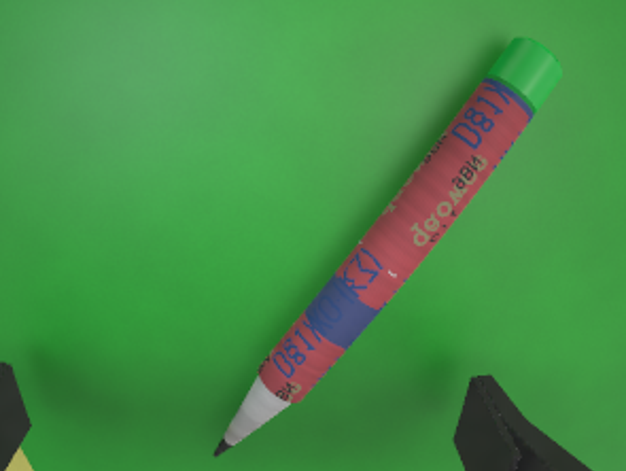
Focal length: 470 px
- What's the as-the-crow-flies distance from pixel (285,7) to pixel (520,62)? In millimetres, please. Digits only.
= 47
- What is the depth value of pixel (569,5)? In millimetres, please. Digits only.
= 87
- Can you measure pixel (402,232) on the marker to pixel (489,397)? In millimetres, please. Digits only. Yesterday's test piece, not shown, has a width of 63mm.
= 42
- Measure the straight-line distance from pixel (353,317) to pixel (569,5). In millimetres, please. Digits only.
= 85
